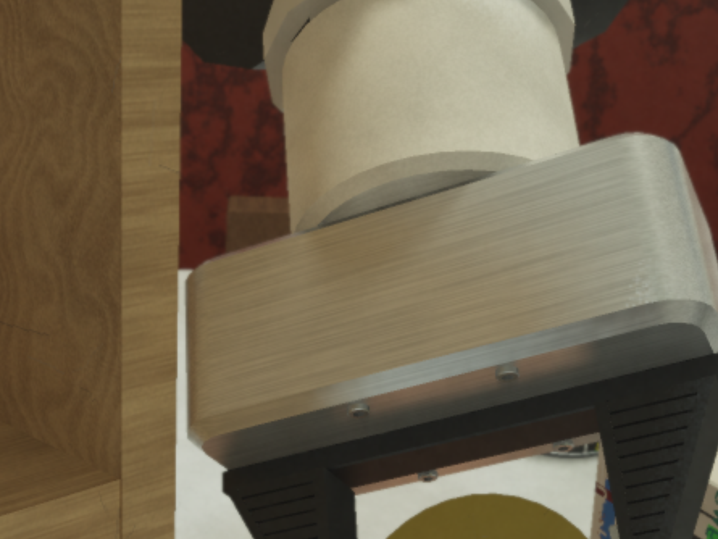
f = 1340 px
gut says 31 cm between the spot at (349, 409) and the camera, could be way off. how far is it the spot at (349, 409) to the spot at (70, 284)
8.4 cm
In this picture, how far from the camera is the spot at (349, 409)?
29.1 cm
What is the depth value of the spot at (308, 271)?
30.6 cm
